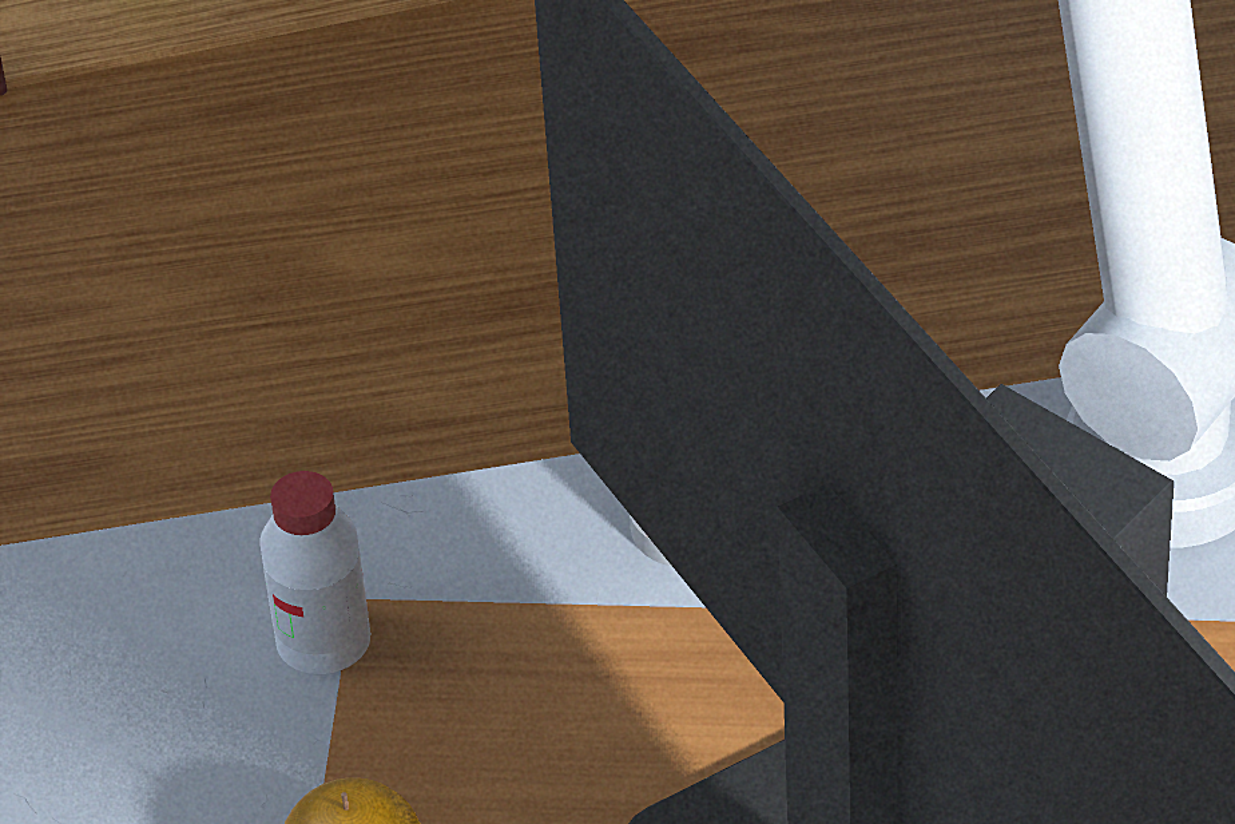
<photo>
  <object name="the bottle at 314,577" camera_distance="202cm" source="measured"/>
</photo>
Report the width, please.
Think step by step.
Depth: about 202.0 cm (your figure)
Opposite edges: (266, 579), (361, 564)
Apparent size = sqrt((361 - 266)^2 + (579 - 564)^2) = 96 px
Focal length: about 4490 px
Actual size = depth * apparent size / focal length = 202.0 * 96 / 4490 = 4.3 cm
